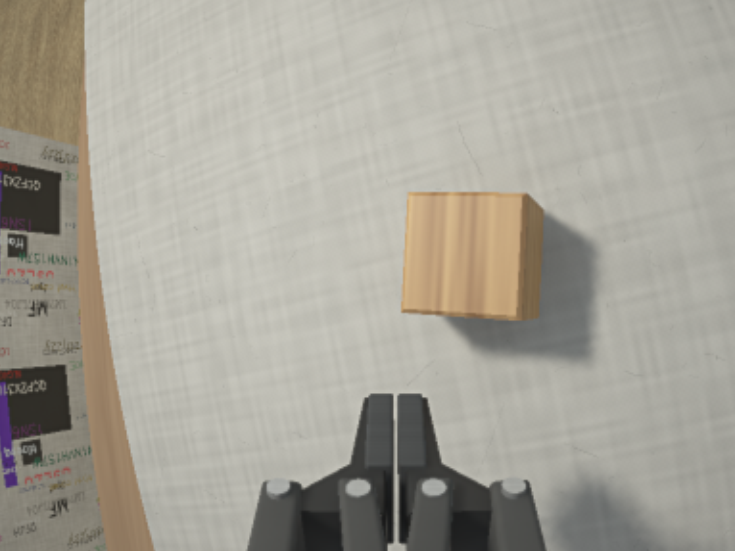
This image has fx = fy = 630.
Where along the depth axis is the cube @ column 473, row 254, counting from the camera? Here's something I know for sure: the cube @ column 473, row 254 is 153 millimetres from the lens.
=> 153 millimetres
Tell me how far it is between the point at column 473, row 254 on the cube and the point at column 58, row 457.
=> 500 millimetres
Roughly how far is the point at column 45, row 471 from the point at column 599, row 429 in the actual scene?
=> 498 millimetres
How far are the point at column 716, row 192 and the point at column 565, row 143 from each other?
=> 47 millimetres
